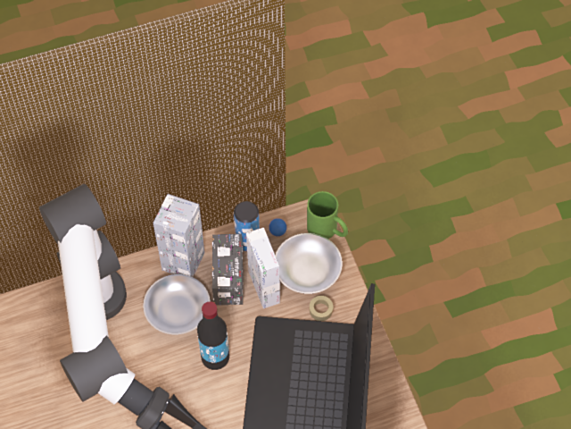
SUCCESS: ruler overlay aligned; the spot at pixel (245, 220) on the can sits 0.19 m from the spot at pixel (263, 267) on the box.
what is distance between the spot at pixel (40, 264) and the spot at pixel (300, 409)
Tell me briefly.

1.33 m

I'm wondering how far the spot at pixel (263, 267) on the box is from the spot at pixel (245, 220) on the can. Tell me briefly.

It comes to 0.19 m.

